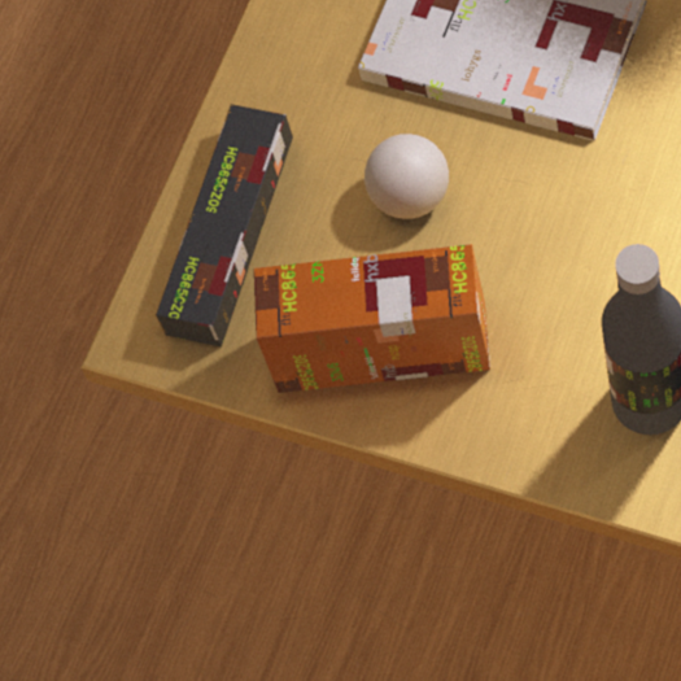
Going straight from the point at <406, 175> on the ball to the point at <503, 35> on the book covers 0.17 m.
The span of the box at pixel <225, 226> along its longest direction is 0.2 m.
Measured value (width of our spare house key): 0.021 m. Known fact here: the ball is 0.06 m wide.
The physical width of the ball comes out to 0.06 m.
